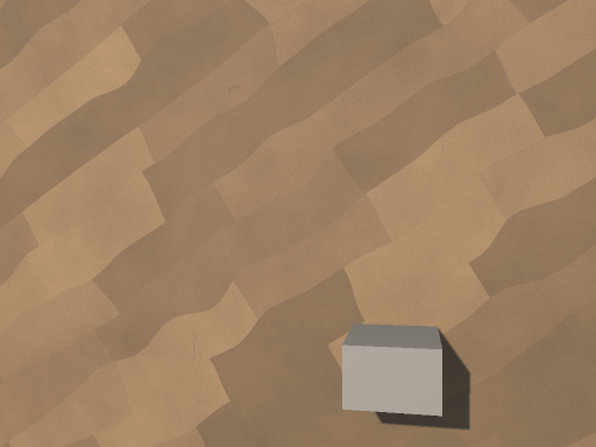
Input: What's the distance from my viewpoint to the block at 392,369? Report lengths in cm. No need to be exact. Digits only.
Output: 19
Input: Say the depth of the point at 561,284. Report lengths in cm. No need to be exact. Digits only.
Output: 21
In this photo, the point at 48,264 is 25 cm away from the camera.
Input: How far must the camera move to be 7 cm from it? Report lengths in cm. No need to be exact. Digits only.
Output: 18
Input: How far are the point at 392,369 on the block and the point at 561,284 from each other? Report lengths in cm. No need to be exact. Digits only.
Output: 7
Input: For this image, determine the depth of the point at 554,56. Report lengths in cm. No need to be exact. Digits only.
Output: 20
